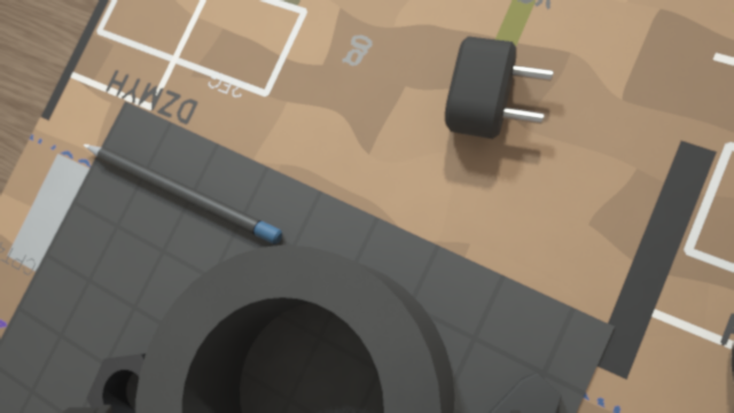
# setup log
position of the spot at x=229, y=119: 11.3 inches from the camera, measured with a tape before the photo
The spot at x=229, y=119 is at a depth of 11.3 inches.
